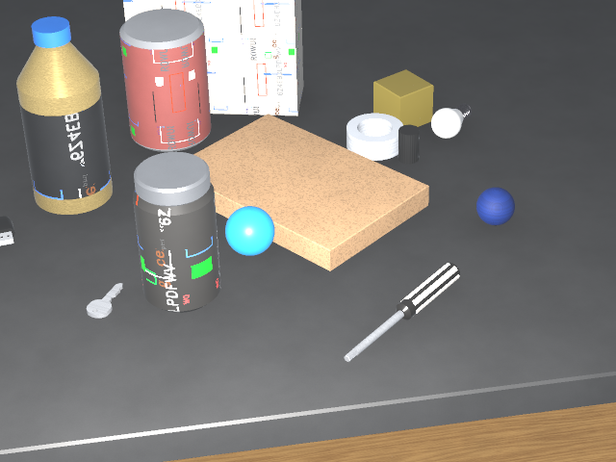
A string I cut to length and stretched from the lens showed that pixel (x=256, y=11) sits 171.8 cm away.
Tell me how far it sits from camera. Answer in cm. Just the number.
171.8
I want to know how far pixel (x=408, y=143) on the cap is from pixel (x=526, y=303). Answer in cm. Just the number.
30.1
